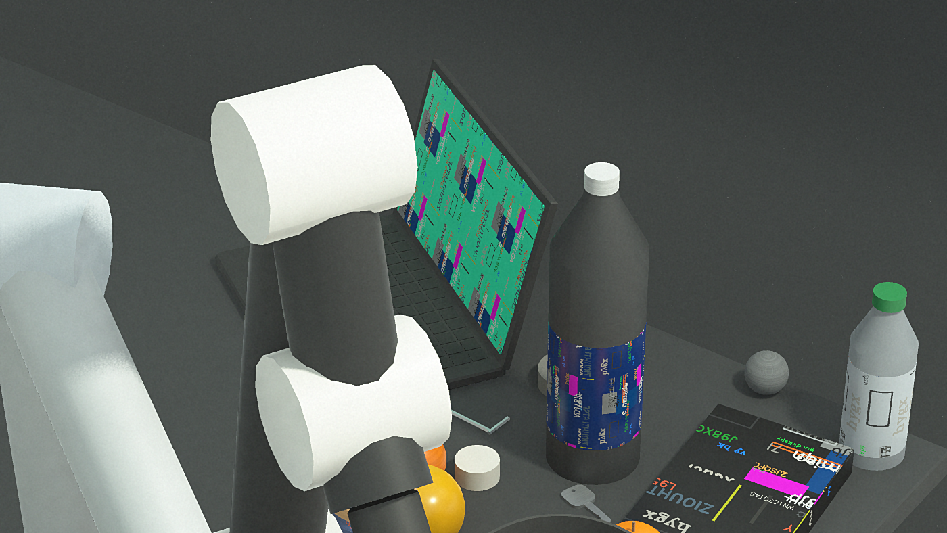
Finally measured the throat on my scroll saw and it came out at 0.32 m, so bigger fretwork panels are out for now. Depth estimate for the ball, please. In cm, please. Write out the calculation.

True span ≈ 4.2 cm
Opposite edges: (744, 372), (788, 372)
Span in pixels = 788 − 744 = 44 px
Focal length ≈ 2380 px
Depth = focal length × true span ÷ span in pixels = 2380 × 4.2 ÷ 44 = 227.2 cm
